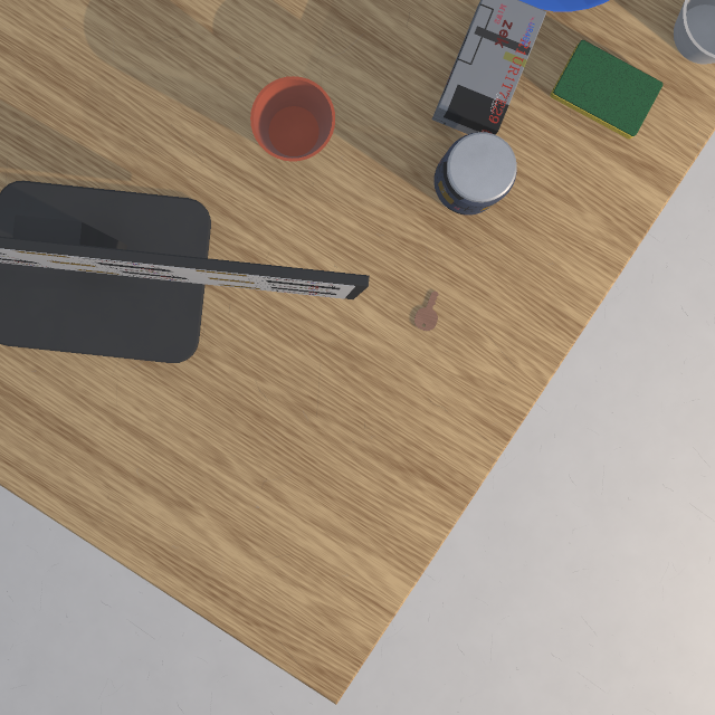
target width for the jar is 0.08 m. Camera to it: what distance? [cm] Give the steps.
True size ≈ 6.8 cm
Edge pixels: (449, 148), (501, 199)
Size in the image = √((501 - 449)² + (199 - 148)²) = 73 px
Focal length ≈ 1330 px
Distance from the camera = focal length · true size / size in the image = 1330 · 6.8 / 73 = 123.9 cm
